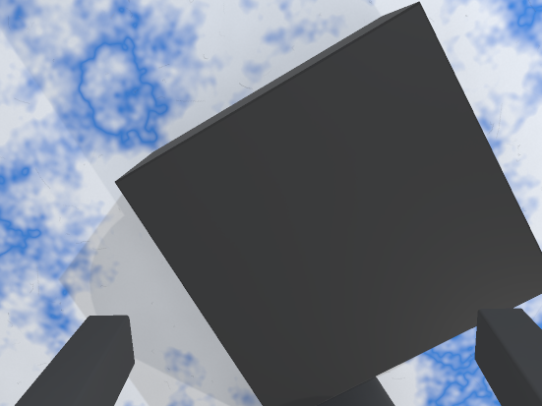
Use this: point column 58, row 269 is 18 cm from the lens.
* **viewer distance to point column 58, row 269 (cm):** 18
